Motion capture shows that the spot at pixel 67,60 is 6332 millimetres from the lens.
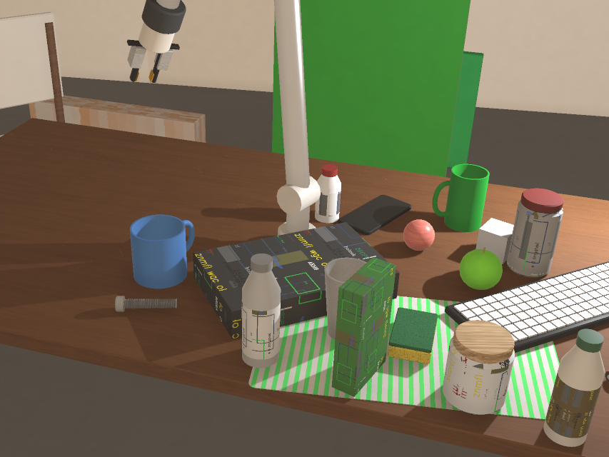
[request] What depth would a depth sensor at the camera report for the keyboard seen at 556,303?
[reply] 1728 millimetres
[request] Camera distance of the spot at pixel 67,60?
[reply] 6332 millimetres
